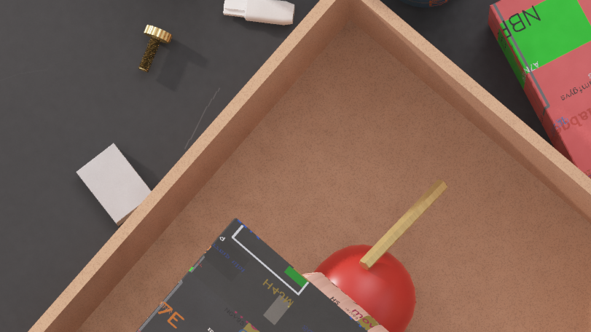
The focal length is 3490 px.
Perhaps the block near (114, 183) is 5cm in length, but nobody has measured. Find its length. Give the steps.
Depth ≈ 236.9 cm
Edges: (94, 157), (135, 209)
Size in the image = √((135 - 94)² + (209 - 157)²) = 66 px
Real size = depth × size in the image / focal length = 236.9 × 66 / 3490 = 4.5 cm
